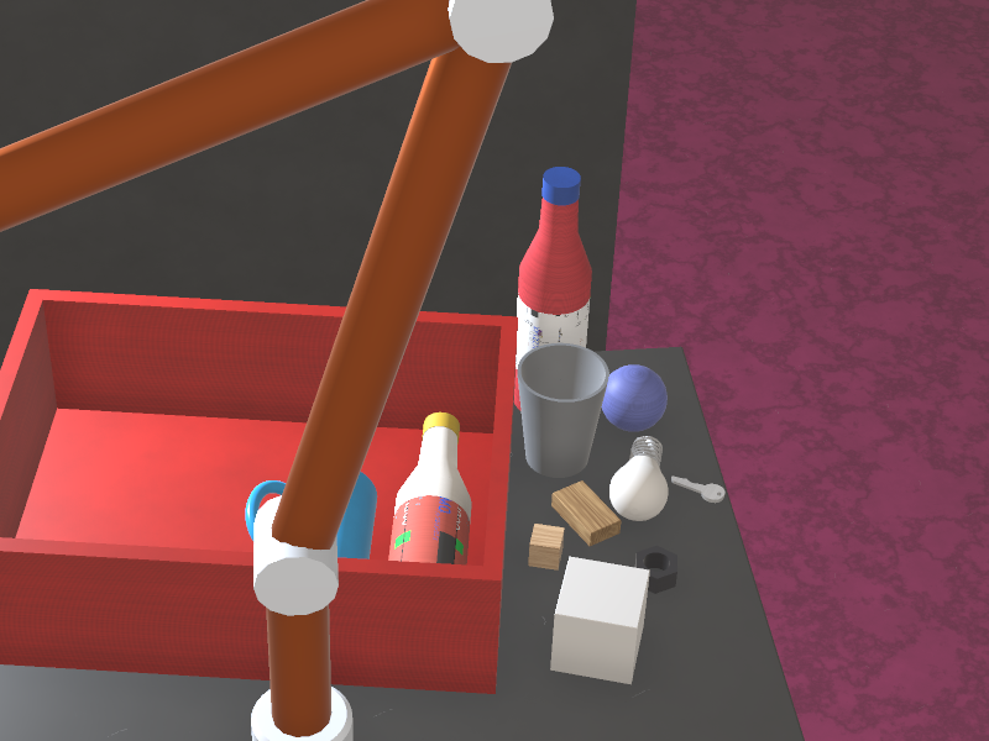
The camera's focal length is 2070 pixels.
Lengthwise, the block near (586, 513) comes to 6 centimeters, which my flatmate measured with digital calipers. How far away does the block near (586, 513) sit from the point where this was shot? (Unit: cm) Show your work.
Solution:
Actual span: about 6.0 cm (given)
Opposite edges: (562, 489), (609, 537)
Span in pixels = sqrt((609 - 562)^2 + (537 - 489)^2) = 67 px
Distance = focal length * actual span / span in pixels = 2070 * 6.0 / 67 = 185.4 cm
